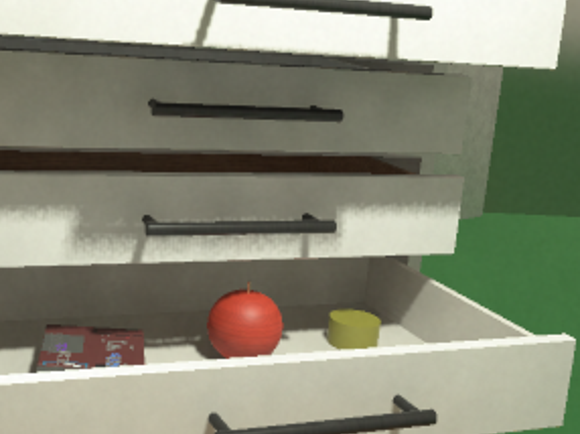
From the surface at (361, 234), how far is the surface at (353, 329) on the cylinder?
0.091 metres
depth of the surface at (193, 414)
0.655 metres
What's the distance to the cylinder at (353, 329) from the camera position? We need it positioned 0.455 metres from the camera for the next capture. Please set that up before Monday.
0.904 metres
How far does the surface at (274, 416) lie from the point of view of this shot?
0.685 metres
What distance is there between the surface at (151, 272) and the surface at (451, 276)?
3.998 metres
